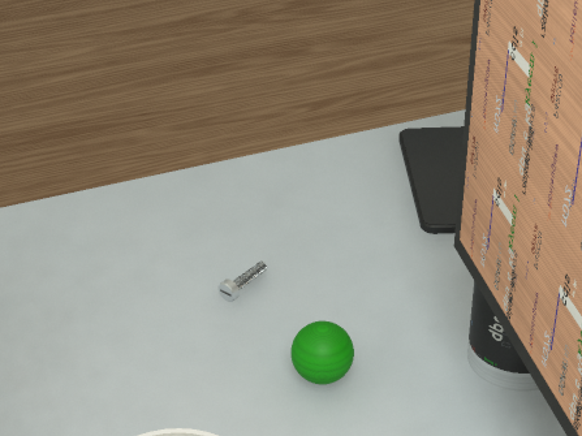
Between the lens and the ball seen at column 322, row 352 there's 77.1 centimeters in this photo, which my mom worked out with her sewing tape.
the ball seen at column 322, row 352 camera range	77.1 centimeters
